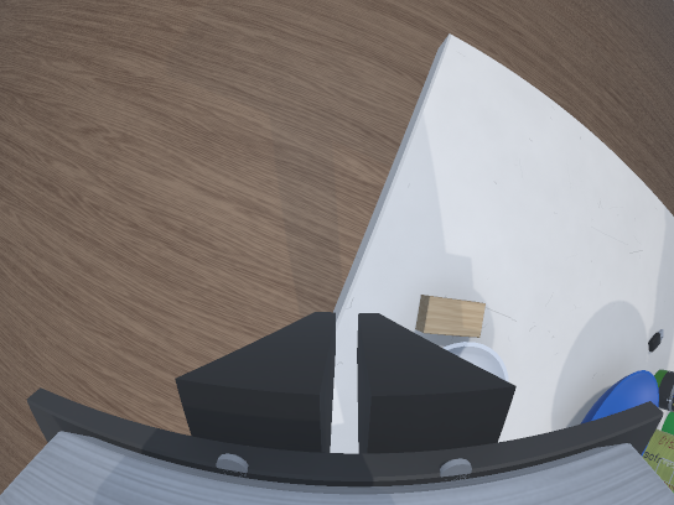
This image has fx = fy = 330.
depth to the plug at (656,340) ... 25.2 cm.
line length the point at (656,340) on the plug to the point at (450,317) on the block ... 31 cm.
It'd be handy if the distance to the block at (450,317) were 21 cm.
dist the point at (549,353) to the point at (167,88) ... 110.5 cm.
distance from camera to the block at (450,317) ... 20.6 cm.
